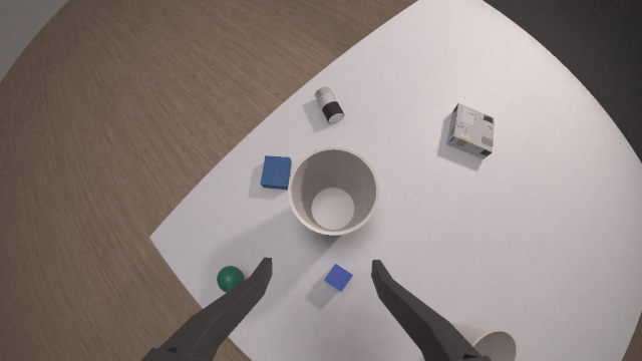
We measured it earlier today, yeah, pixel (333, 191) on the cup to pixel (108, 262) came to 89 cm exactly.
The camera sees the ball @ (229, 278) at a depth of 21 cm.
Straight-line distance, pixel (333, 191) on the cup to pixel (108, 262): 89 cm.
